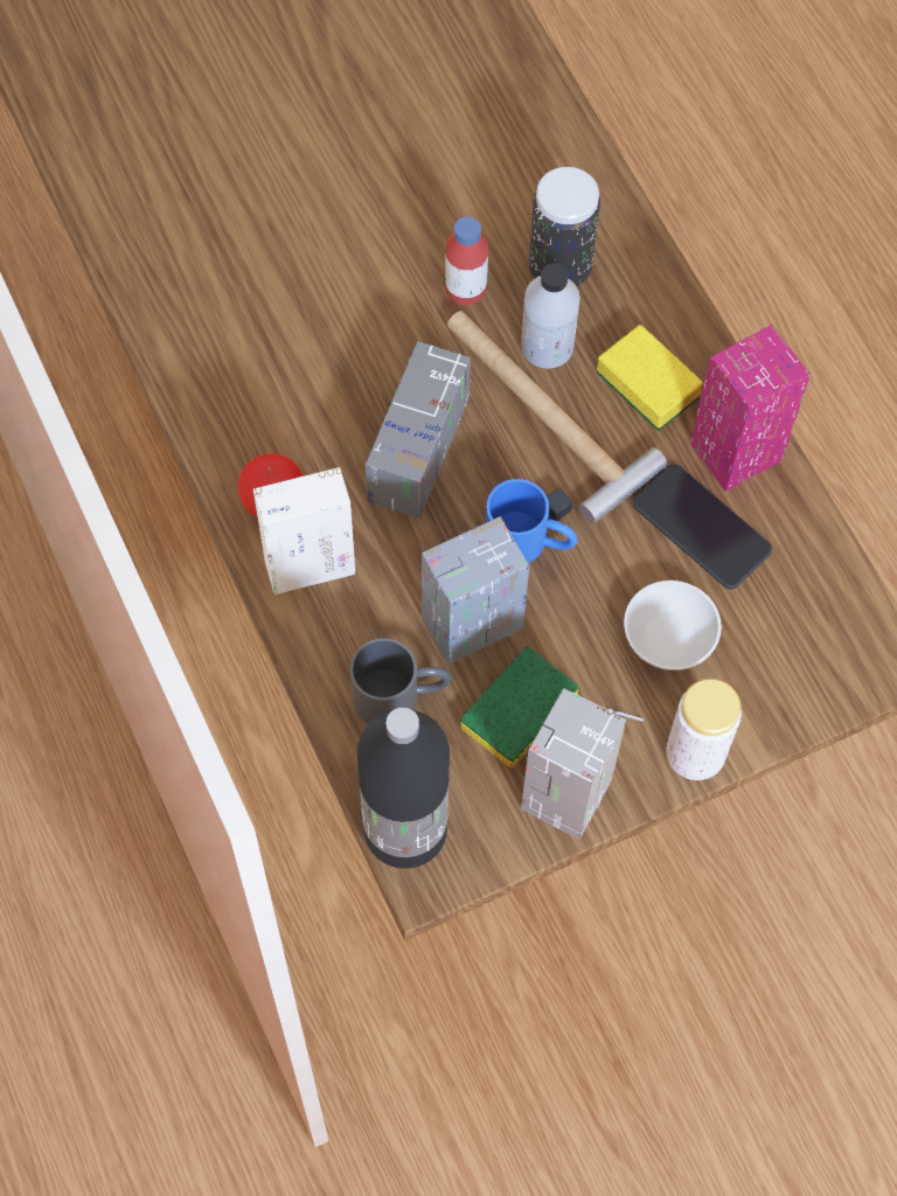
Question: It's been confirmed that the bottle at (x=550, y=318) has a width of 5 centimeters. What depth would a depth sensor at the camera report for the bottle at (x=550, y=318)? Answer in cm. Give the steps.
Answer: Actual size = 5.0 cm (as stated)
Endpoints: (523, 313), (576, 317)
Size in the image = √((576 - 523)² + (317 - 313)²) = 53 px
Focal length ≈ 2110 px
Distance from the camera = focal length · actual size / size in the image = 2110 · 5.0 / 53 = 199.1 cm
